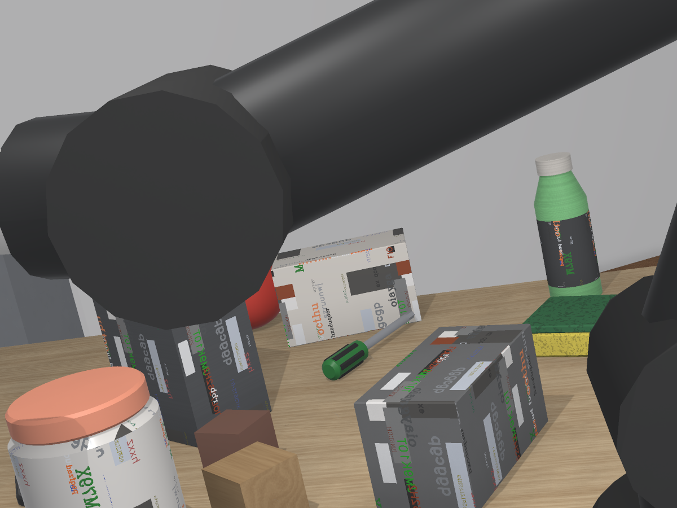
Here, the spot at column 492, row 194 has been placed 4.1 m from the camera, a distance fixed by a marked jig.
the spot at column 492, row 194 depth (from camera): 4.1 m.
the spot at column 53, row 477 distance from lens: 0.682 m.
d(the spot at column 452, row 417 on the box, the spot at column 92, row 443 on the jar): 0.214 m.
